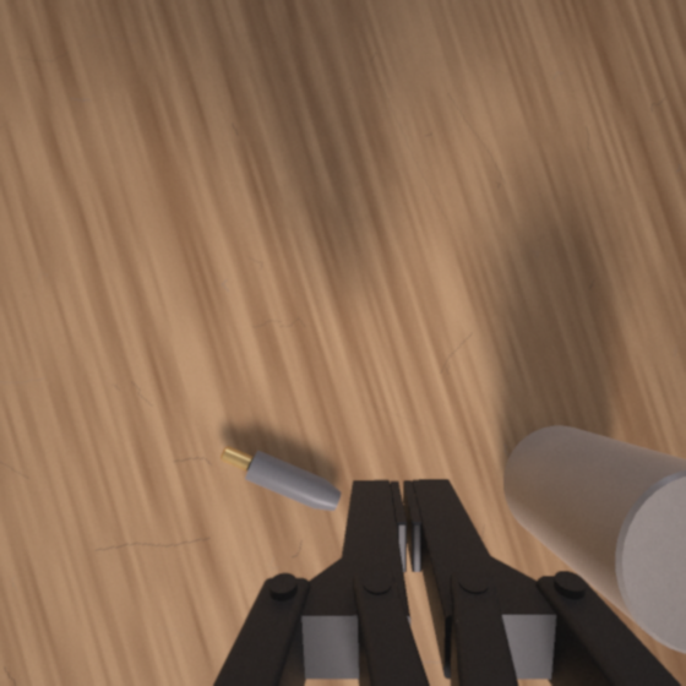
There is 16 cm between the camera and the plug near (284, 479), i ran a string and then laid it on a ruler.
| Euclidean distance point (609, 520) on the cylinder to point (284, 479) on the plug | 10 cm |
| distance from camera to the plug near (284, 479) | 16 cm |
